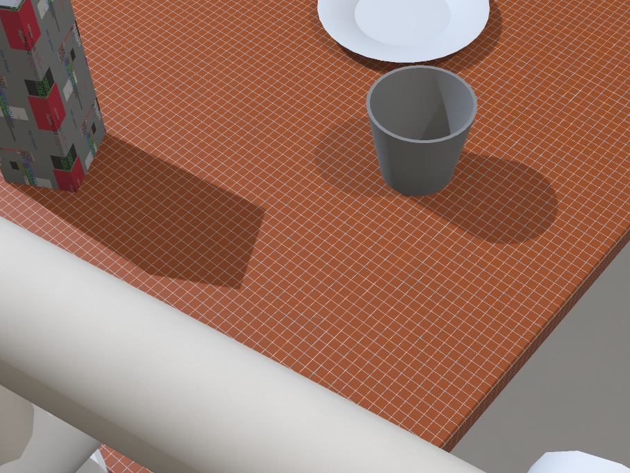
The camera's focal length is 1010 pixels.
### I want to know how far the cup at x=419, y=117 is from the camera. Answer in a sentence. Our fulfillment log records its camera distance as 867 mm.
It's 867 mm away.

